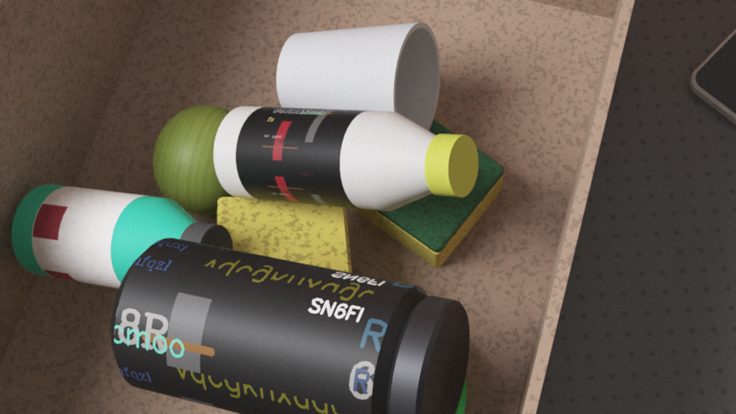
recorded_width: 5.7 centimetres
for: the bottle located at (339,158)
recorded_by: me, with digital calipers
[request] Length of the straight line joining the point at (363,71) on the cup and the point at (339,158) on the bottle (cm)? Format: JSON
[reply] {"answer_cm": 9}
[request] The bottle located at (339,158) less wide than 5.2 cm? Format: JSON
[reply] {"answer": false}
